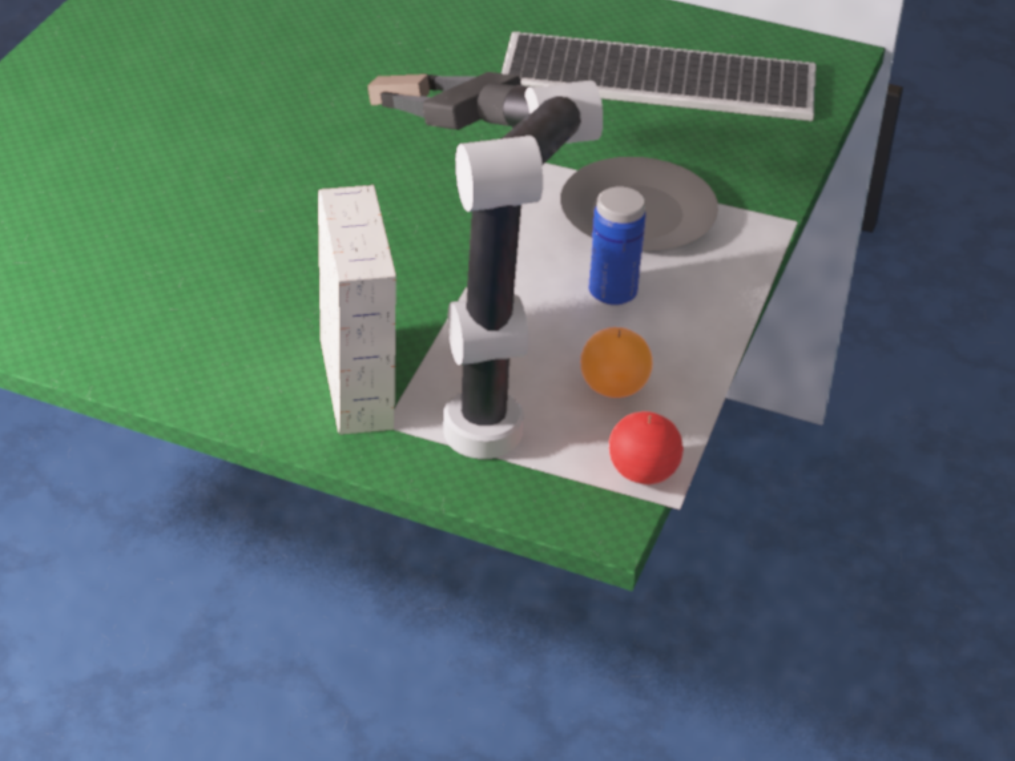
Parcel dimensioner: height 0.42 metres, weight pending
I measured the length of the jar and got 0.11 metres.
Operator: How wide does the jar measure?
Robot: 0.04 metres
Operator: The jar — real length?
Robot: 0.11 metres
